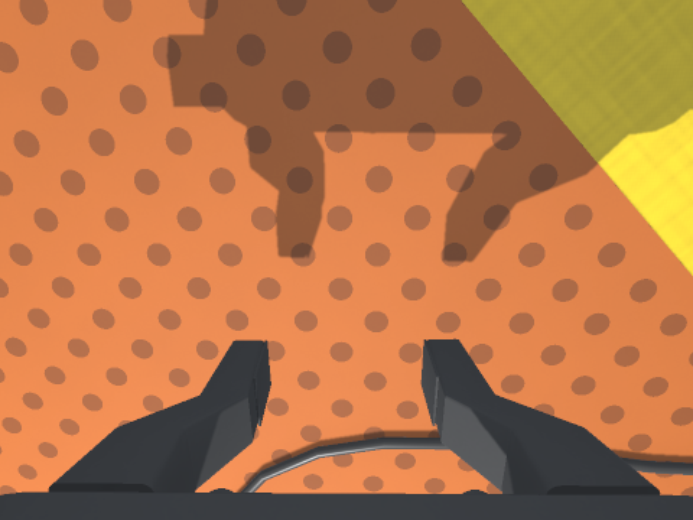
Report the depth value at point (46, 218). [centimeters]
About 12.8 centimeters

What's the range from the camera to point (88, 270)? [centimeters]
About 13.4 centimeters

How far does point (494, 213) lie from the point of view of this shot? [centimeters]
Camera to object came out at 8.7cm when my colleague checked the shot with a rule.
8.7 centimeters

